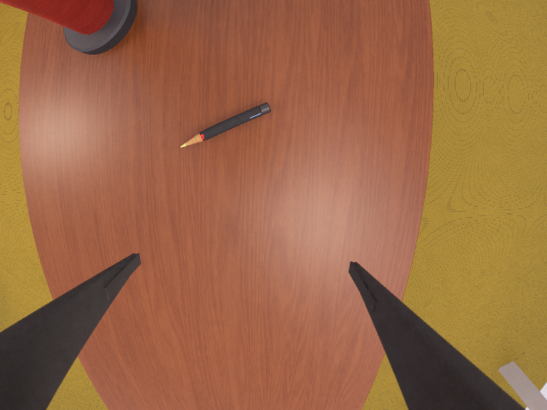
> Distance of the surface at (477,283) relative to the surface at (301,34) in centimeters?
approx. 173.8 cm
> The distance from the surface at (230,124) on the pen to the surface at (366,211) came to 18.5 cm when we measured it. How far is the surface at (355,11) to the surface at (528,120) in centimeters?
approx. 177.7 cm
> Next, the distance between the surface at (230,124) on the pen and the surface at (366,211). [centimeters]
18.5 cm
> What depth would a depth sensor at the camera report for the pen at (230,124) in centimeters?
approx. 27.2 cm
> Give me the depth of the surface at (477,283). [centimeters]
approx. 142.8 cm
